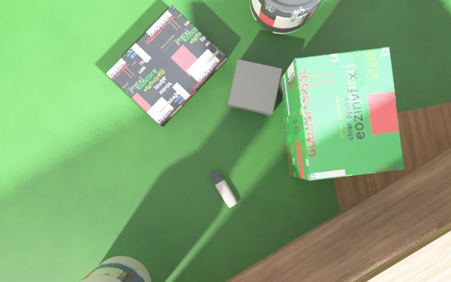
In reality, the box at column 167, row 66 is 3.5 inches wide.
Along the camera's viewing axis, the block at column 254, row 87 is 25.8 inches out.
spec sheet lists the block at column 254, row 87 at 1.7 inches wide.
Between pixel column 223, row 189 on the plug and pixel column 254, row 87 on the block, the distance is 4.2 inches.
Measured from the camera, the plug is 27.6 inches away.
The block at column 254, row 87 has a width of 1.7 inches.
